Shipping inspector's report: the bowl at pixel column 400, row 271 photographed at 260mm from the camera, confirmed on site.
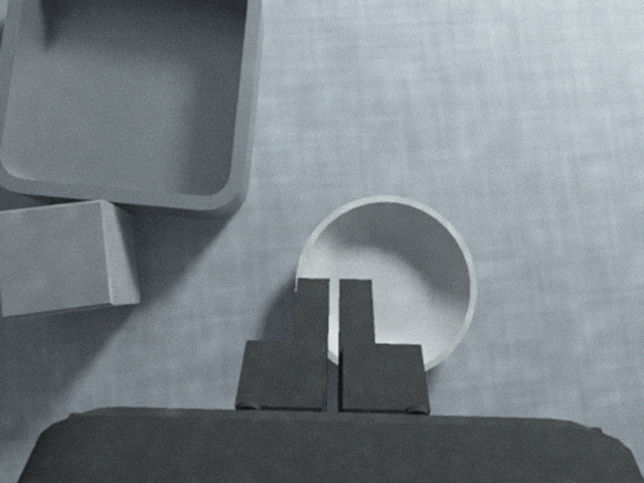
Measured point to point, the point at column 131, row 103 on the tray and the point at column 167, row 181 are 43mm apart.
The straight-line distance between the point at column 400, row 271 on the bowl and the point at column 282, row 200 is 69mm.
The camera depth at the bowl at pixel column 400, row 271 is 260mm.
